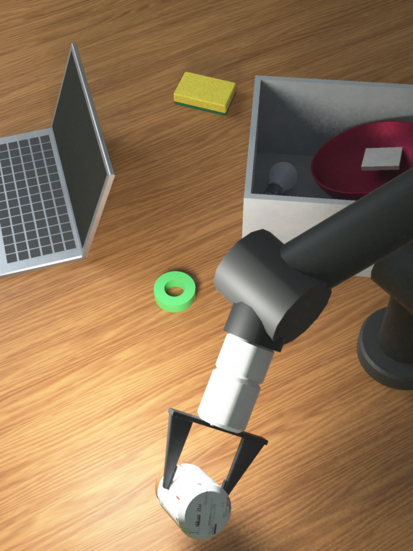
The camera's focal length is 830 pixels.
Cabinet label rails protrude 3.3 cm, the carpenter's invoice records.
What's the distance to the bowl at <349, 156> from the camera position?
It's roughly 138 cm from the lens.
